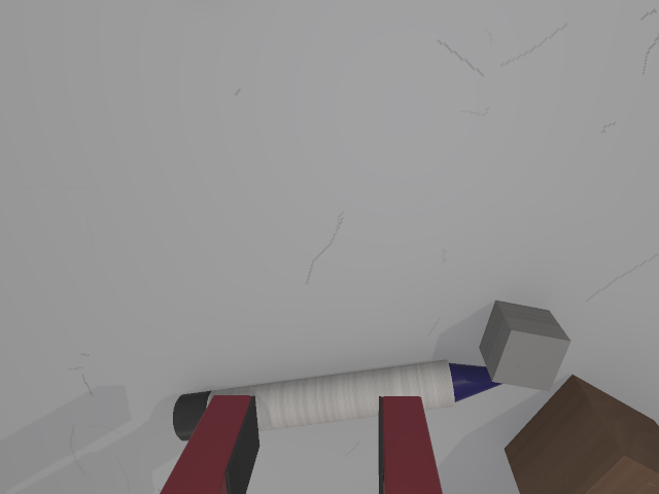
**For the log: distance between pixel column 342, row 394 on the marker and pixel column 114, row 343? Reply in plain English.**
roughly 3.5 in

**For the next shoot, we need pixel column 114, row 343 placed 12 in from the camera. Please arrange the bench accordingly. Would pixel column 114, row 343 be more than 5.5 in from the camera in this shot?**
Yep

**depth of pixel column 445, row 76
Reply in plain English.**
Pixel column 445, row 76 sits about 6 in away.

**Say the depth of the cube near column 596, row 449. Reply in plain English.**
Depth: 6.3 in.

